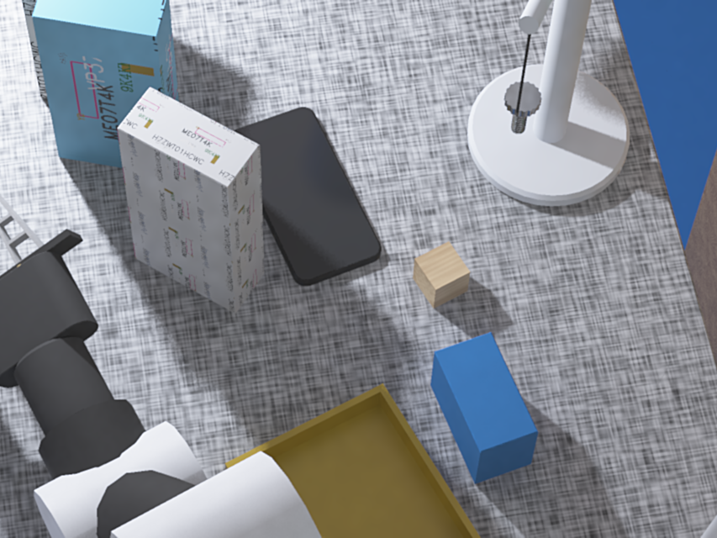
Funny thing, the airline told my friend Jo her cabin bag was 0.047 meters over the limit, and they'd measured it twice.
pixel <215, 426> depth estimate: 1.53 meters
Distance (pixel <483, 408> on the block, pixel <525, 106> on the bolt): 0.23 meters
